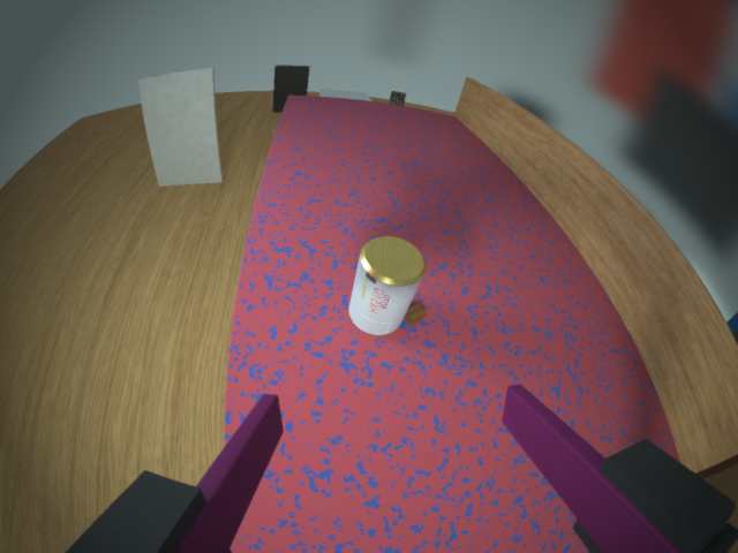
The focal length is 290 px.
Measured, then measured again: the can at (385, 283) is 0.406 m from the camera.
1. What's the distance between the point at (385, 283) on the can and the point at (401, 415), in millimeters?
213 mm
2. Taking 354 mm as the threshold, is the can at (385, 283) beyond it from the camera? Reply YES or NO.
YES
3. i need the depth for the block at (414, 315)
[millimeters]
That's 534 mm.
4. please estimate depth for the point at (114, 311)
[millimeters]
1463 mm from the camera.
